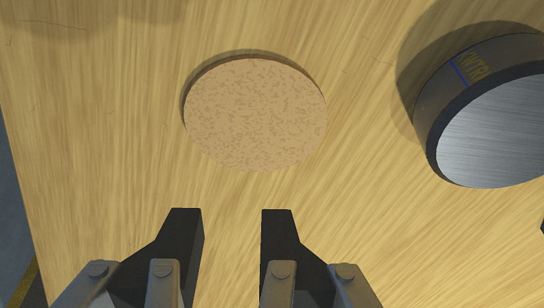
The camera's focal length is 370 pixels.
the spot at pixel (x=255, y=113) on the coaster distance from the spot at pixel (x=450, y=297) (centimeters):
31
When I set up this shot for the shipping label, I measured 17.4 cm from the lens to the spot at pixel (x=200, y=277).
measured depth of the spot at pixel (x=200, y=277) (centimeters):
17.4
